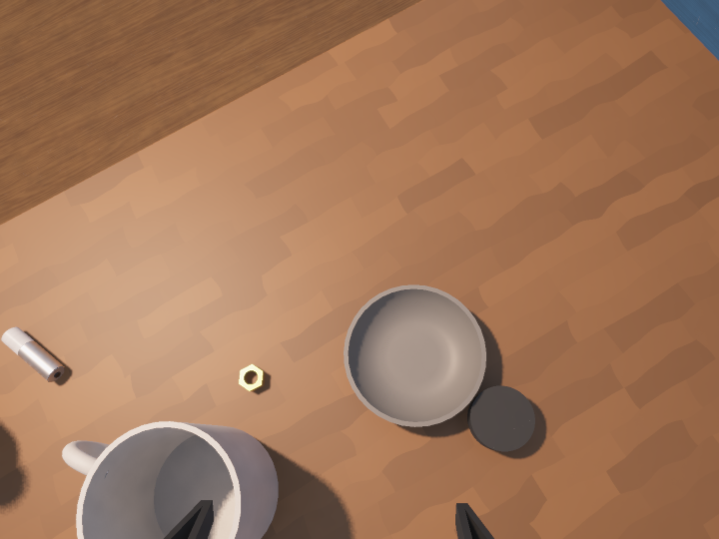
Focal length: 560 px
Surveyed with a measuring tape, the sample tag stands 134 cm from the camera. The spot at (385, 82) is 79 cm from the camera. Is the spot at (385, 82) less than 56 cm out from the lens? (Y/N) N.
